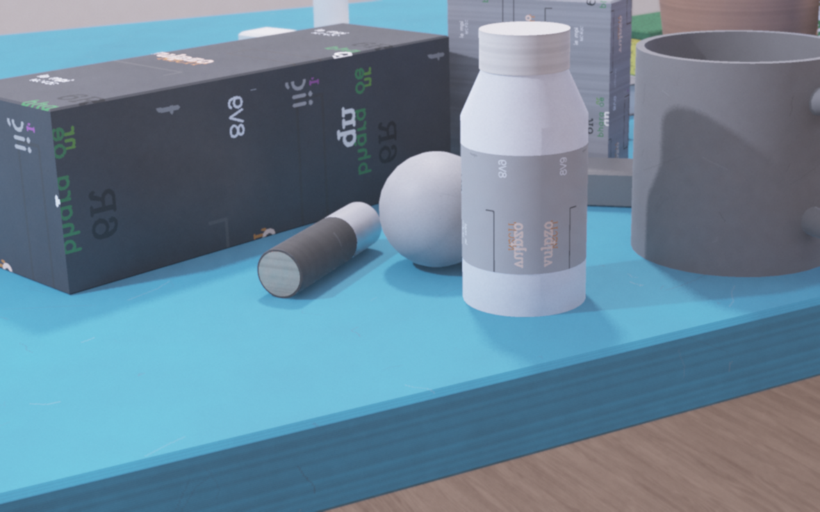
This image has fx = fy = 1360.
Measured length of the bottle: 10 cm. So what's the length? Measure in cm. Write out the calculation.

Real span = 10.0 cm, as given
So the length is 10.0 cm.
